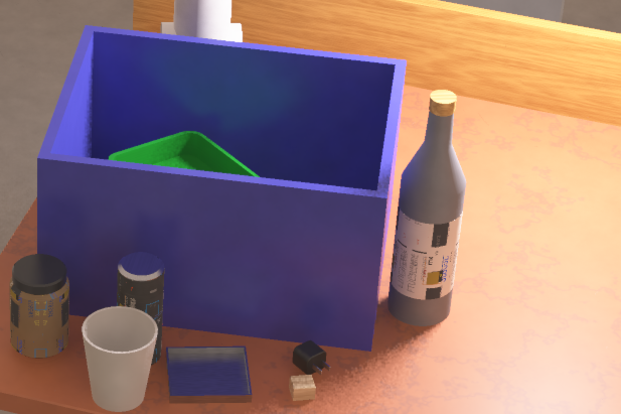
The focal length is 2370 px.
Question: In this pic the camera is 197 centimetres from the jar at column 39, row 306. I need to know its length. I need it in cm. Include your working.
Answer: Depth = 197.0 cm (as stated)
Edge pixels: (39, 254), (39, 358)
Apparent span = 358 - 254 = 104 px
True span = depth * apparent span / focal length = 197.0 * 104 / 2370 = 8.6 cm
